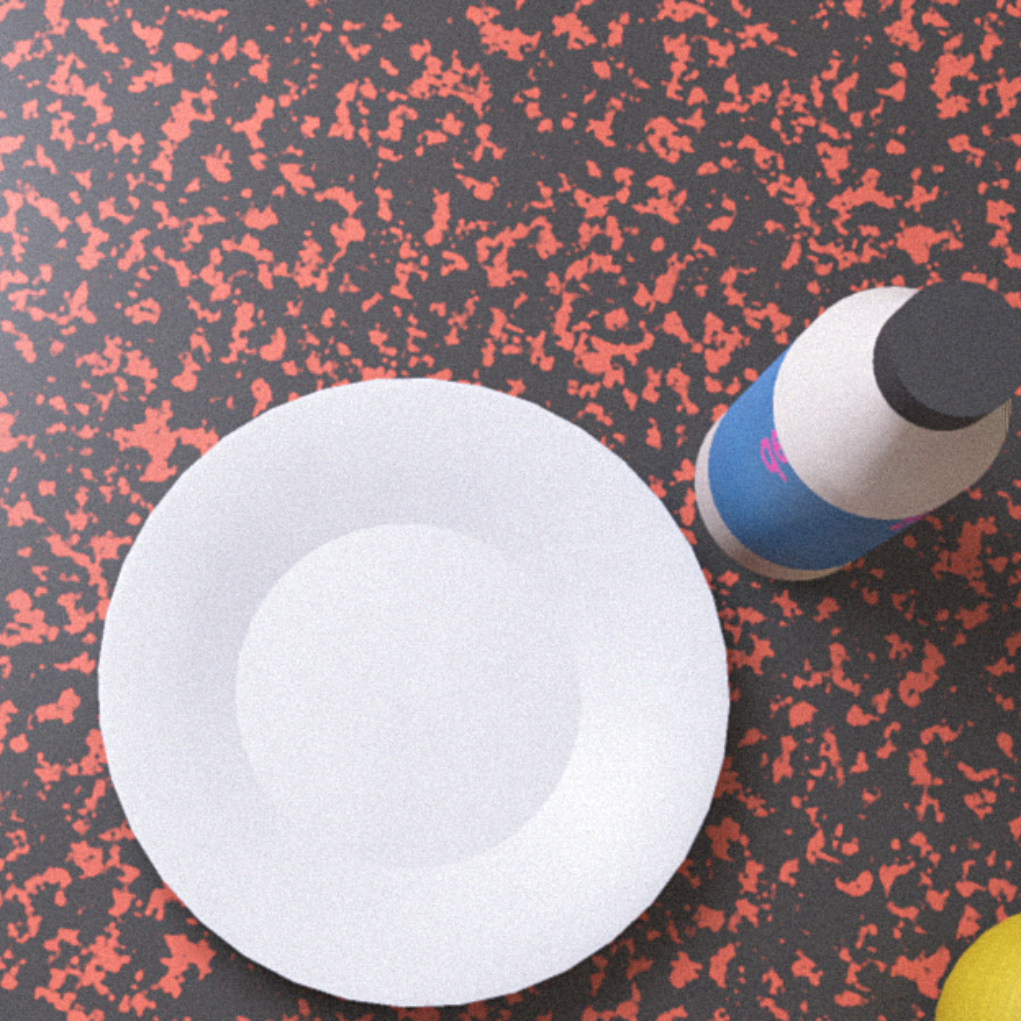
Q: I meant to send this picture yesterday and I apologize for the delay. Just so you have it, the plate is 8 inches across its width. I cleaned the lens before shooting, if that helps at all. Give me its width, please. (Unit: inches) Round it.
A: 8 inches
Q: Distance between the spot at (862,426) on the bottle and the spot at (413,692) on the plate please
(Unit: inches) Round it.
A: 7 inches
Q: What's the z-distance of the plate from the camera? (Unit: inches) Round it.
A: 32 inches
